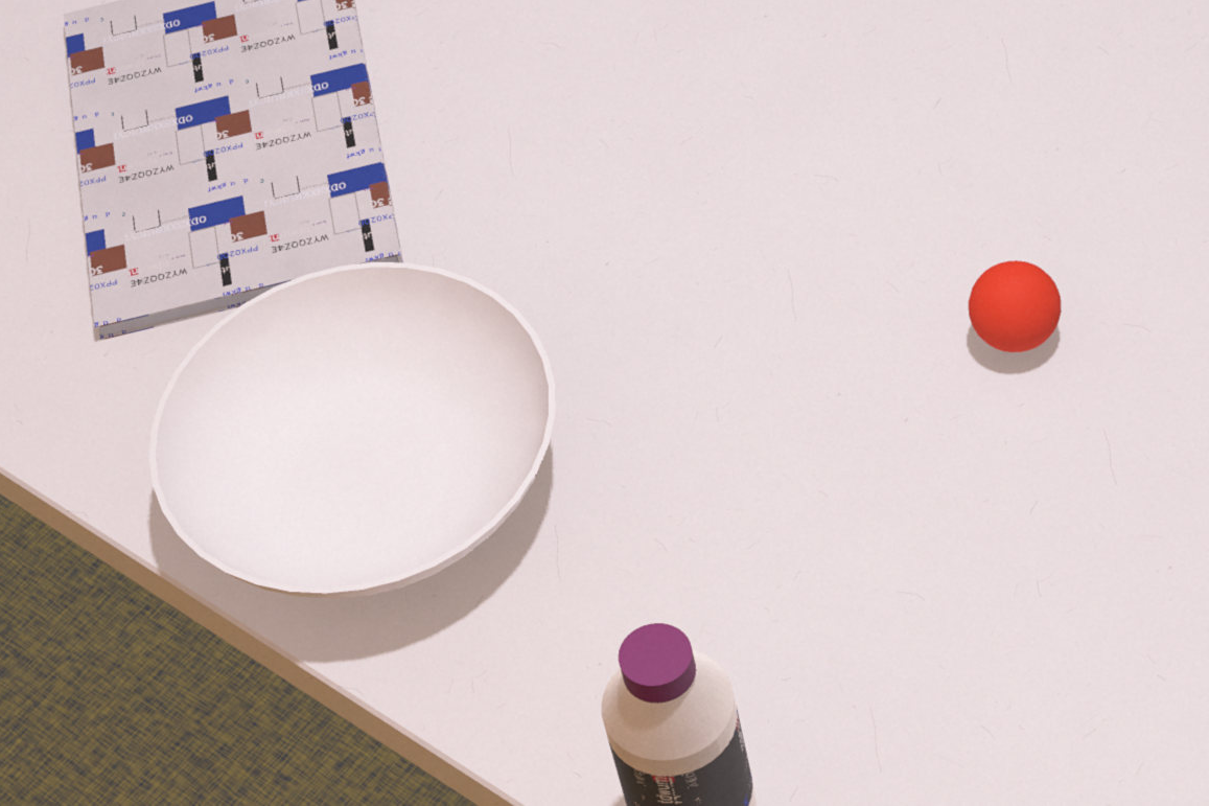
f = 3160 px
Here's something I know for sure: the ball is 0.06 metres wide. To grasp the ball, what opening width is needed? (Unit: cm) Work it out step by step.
True span = 6.0 cm (from the question)
There's nothing to calculate: the width is 6.0 cm.
